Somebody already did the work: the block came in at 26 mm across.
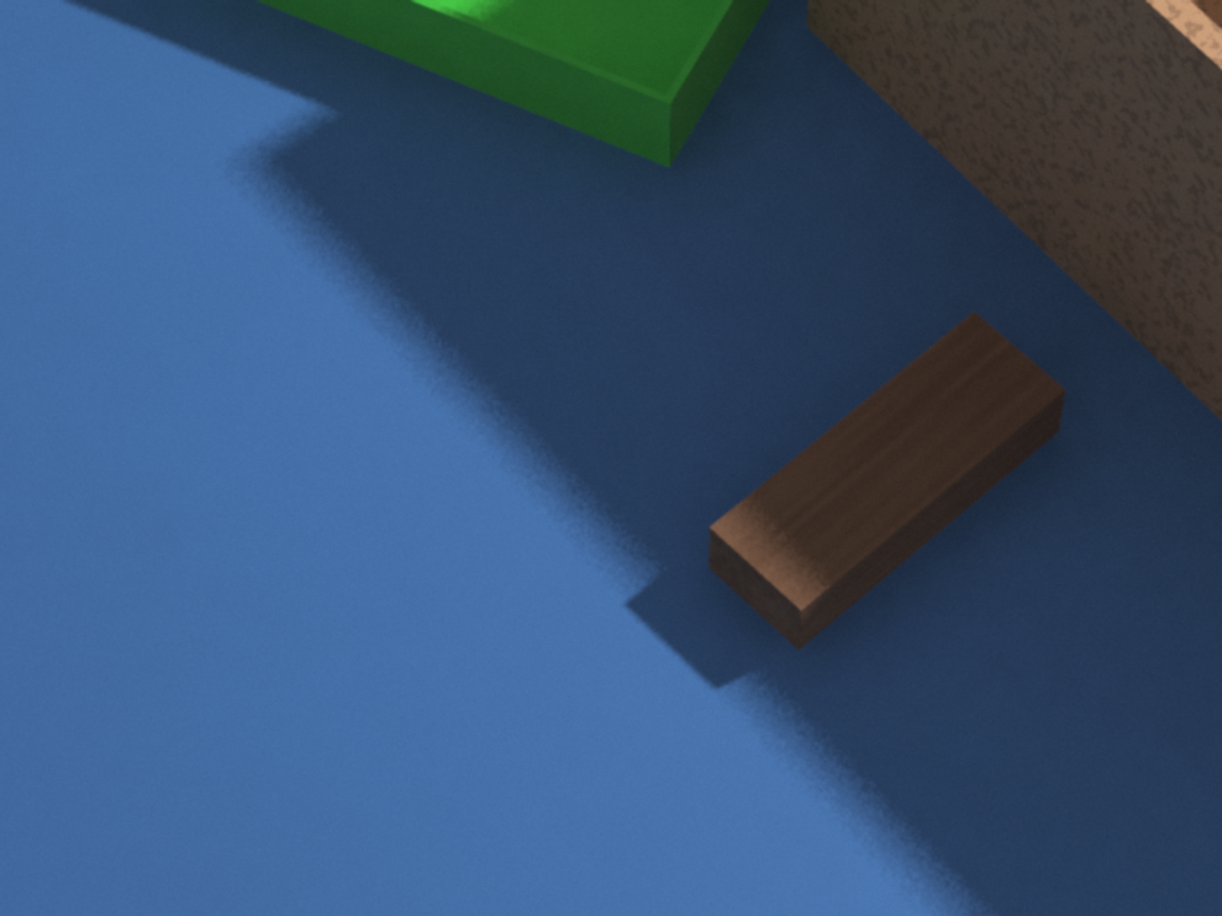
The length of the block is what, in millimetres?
67
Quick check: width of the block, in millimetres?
26
